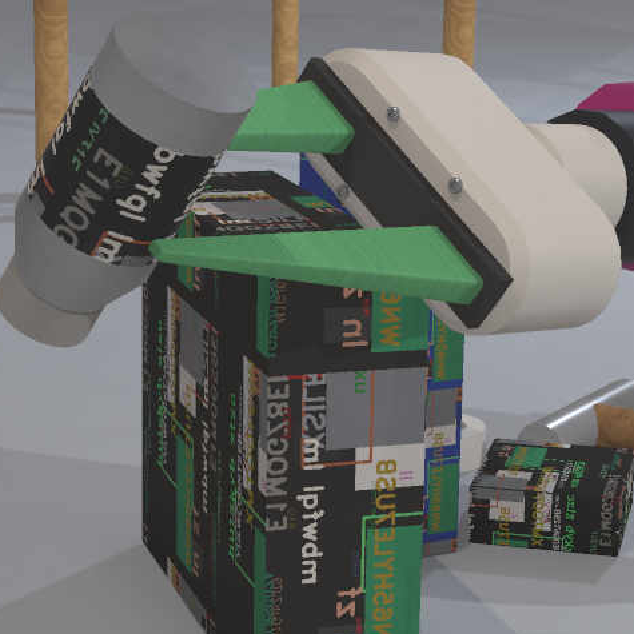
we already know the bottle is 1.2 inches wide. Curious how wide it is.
1.2 inches
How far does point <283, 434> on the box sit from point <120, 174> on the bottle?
6.7 inches
